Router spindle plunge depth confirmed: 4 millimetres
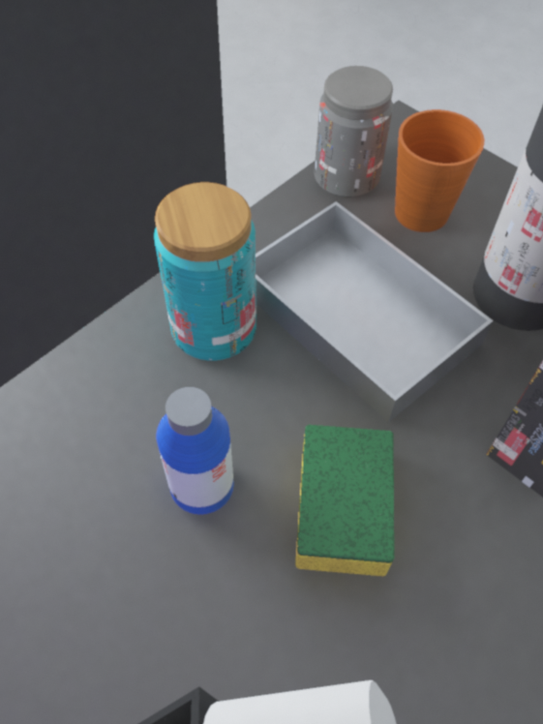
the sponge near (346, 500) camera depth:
514 millimetres
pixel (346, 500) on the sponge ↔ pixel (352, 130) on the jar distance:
357 millimetres
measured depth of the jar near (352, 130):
675 millimetres
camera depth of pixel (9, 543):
530 millimetres
